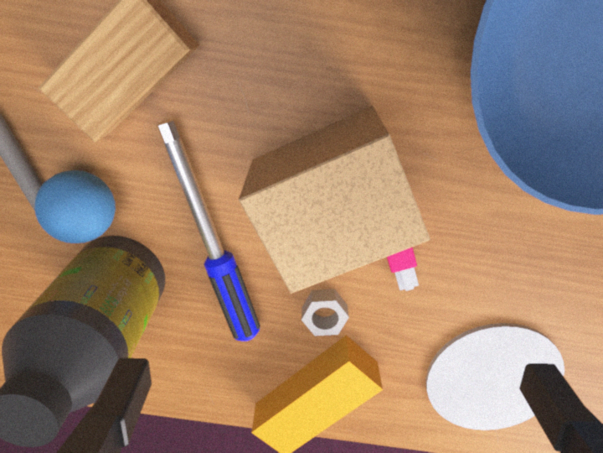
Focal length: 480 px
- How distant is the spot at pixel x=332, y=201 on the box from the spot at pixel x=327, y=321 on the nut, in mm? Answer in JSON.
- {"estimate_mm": 120}
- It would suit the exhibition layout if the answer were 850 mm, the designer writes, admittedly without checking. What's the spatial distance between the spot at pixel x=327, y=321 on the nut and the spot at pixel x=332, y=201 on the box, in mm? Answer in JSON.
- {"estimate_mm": 120}
